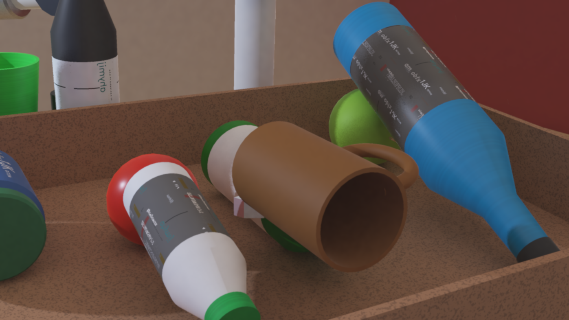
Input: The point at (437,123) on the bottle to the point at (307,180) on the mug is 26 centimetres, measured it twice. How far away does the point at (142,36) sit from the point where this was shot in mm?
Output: 4211 millimeters.
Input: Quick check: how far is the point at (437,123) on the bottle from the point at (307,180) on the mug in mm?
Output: 260 millimeters.
